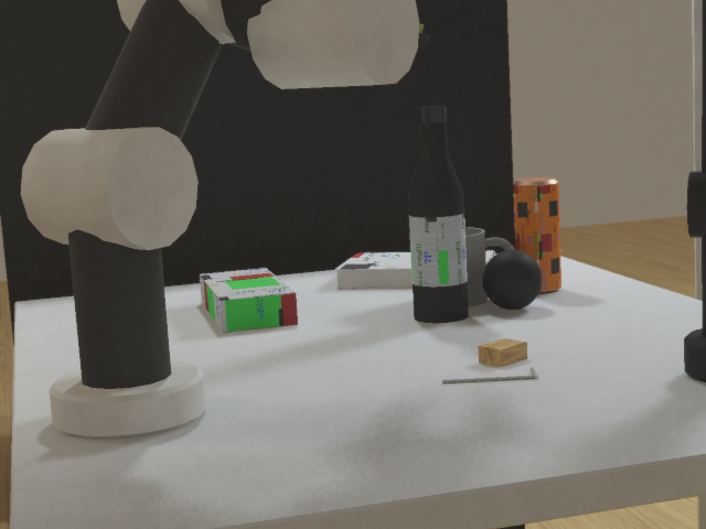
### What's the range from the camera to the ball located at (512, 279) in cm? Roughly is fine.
It's 132 centimeters away.

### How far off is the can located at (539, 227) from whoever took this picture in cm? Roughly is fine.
That's 141 centimeters.

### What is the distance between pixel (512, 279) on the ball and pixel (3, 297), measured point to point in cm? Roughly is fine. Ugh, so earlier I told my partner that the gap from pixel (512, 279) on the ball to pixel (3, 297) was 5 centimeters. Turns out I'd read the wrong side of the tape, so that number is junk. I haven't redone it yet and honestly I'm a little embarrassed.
roughly 418 centimeters

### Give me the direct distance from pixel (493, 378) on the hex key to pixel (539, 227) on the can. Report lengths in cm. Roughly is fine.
Approximately 40 centimeters.

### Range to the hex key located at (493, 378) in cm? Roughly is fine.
The camera is 106 centimeters from the hex key located at (493, 378).

